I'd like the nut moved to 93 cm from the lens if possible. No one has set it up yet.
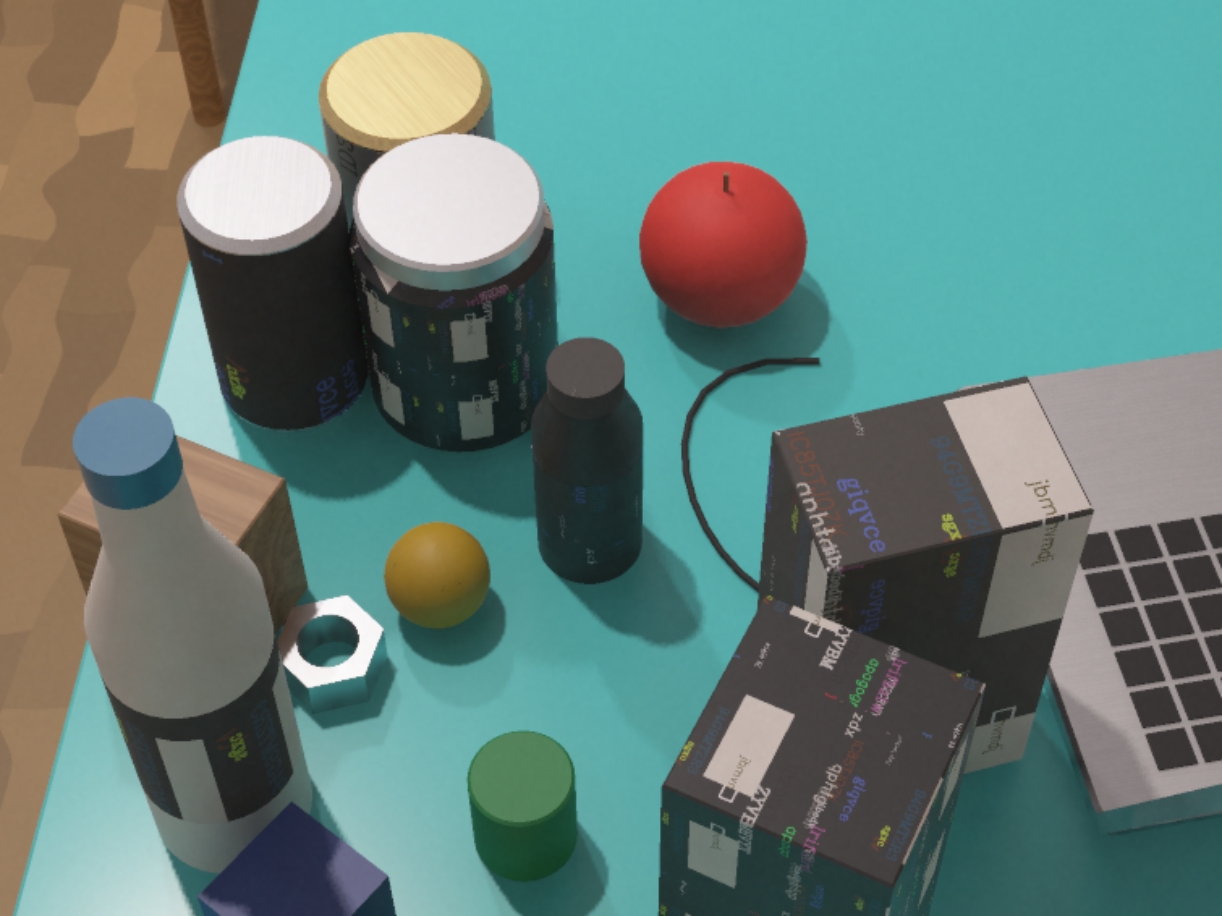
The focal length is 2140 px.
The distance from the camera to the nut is 86.4 cm.
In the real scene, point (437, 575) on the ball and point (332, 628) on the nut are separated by 5.3 cm, point to point.
